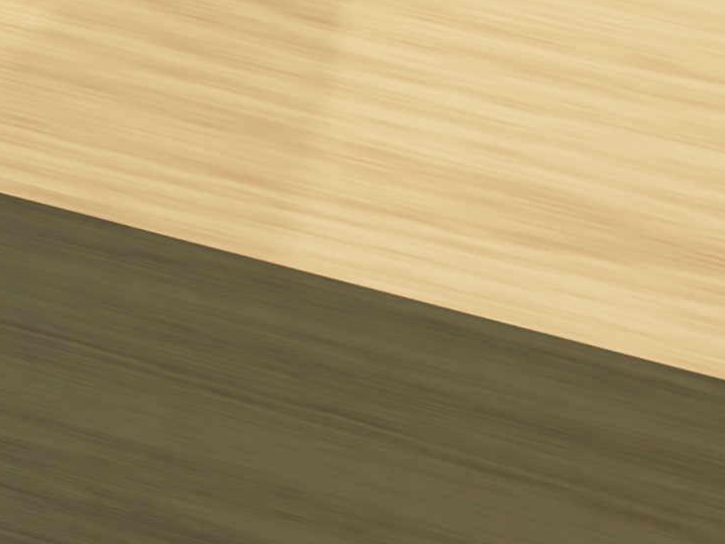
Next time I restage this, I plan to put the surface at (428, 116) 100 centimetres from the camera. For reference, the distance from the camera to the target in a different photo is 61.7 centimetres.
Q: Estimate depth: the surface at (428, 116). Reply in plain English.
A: The surface at (428, 116) is at a depth of 53.9 centimetres.
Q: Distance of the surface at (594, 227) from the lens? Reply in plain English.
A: Seen from the camera, the surface at (594, 227) lies at a depth of 52 centimetres.
